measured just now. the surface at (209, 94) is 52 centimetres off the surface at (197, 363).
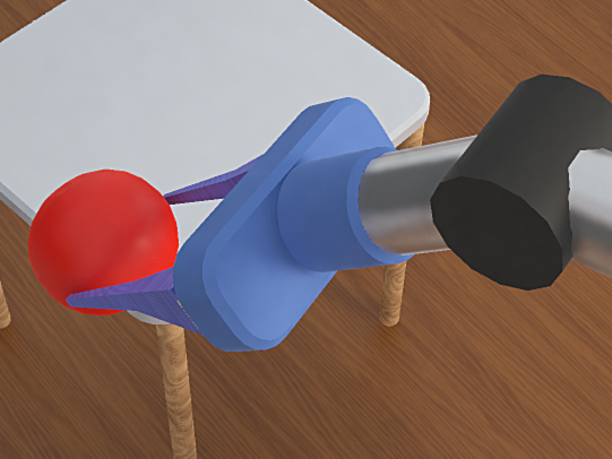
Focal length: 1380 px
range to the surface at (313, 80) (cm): 176
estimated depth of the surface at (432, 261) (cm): 222
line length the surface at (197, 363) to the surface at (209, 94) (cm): 52
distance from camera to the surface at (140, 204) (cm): 74
